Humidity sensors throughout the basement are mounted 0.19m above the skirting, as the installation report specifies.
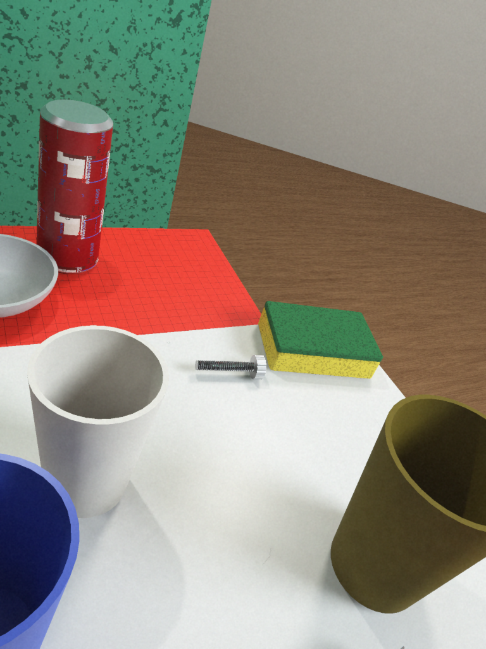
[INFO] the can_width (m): 0.05
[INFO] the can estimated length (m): 0.14
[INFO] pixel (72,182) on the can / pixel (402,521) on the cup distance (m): 0.33
